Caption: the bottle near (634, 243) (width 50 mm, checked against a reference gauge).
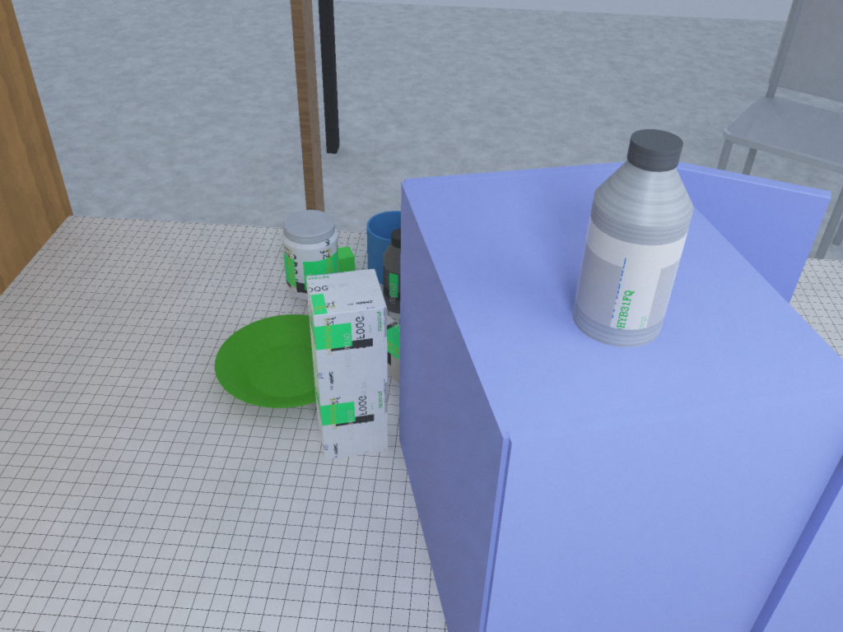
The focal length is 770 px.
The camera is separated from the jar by 883 mm.
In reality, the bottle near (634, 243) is 50 mm wide.
